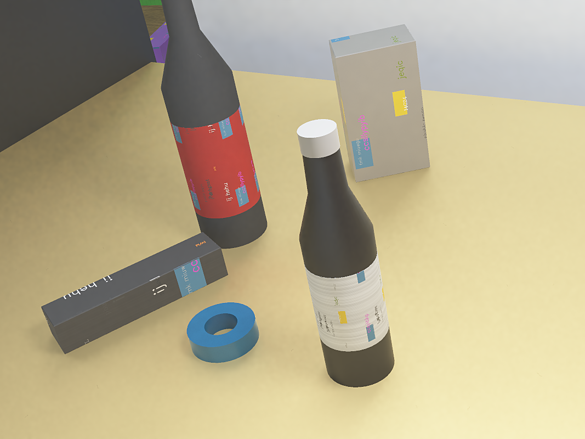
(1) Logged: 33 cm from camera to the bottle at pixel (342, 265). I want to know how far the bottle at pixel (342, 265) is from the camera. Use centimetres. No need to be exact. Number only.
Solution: 33
